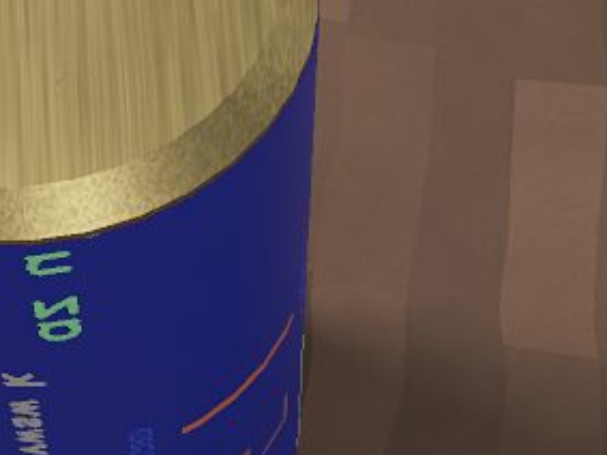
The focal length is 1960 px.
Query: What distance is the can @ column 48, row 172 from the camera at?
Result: roughly 200 mm
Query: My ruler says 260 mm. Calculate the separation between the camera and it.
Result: 260 mm
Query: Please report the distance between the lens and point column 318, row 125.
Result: roughly 456 mm
